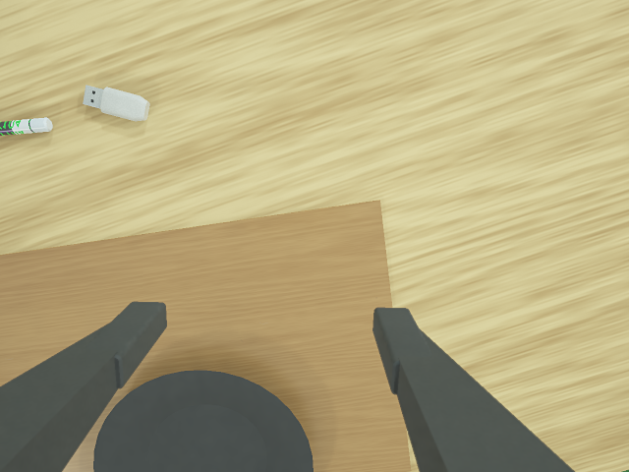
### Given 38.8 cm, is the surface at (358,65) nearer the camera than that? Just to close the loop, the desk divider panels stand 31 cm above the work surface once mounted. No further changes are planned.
Yes

